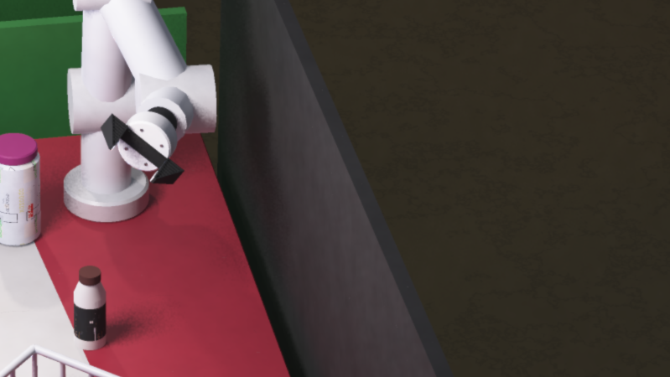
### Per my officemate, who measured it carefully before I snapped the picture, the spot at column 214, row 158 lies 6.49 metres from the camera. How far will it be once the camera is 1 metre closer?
5.49 metres

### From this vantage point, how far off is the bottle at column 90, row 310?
About 4.48 metres

